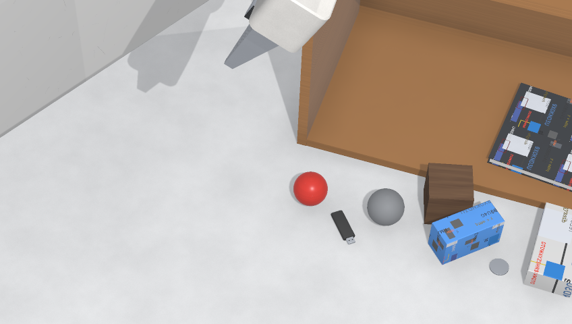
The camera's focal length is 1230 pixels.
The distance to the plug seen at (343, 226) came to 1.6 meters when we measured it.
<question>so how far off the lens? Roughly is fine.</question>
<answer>From what you told me, 1.6 meters.</answer>
